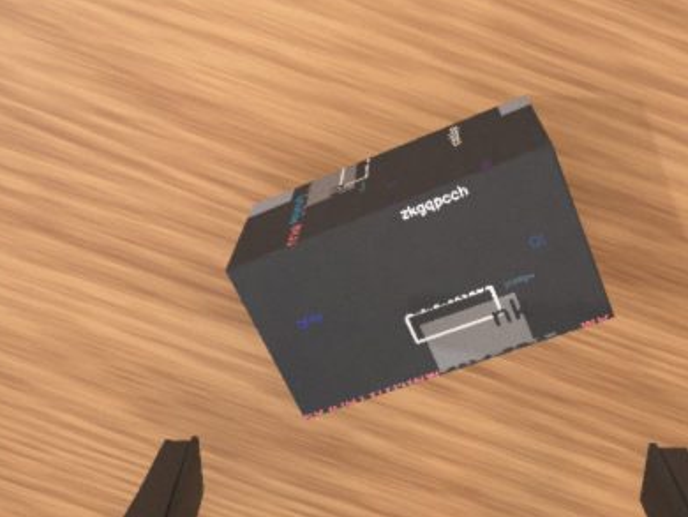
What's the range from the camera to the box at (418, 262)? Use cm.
24.3
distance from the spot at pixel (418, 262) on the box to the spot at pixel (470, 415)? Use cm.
10.5
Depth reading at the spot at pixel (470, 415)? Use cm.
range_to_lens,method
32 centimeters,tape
32
